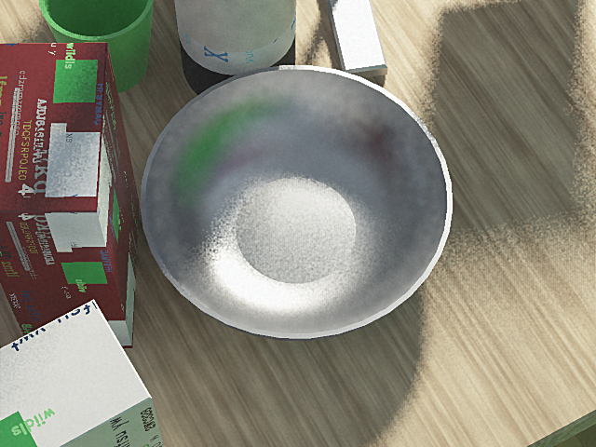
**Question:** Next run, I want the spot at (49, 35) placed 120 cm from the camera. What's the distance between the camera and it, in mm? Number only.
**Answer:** 904

